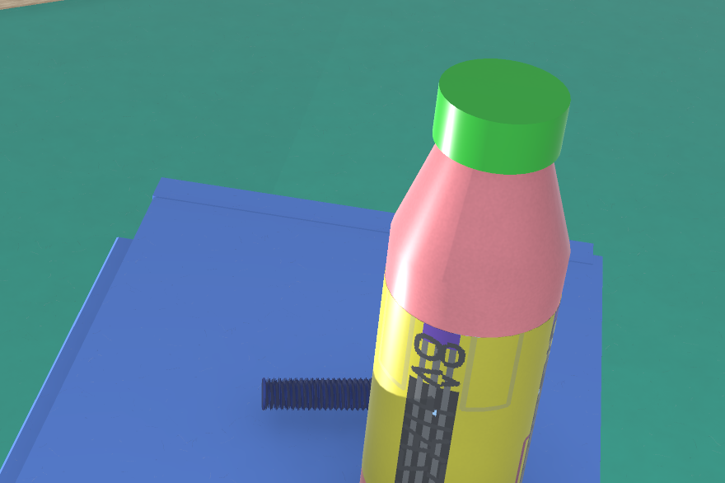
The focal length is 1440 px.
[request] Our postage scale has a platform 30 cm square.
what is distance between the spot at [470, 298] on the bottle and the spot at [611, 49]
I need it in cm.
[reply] 327.3 cm.
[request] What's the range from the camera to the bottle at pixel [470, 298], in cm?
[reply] 33.2 cm.
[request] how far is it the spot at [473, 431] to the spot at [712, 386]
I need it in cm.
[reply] 222.9 cm.
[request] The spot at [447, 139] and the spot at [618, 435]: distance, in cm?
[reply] 211.8 cm.
